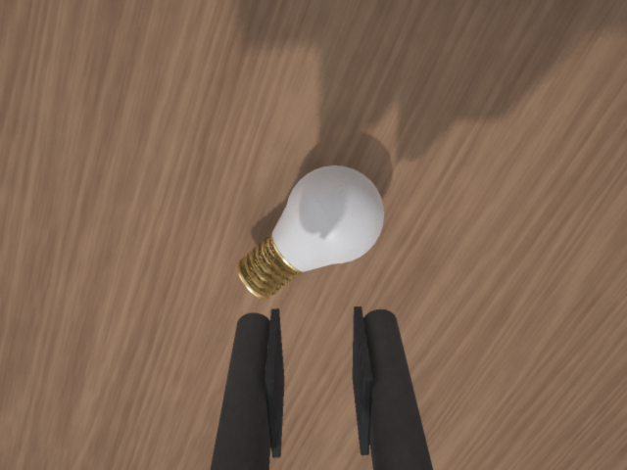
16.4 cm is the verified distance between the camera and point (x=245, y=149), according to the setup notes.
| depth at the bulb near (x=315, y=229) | 14.6 cm |
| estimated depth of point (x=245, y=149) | 16.4 cm |
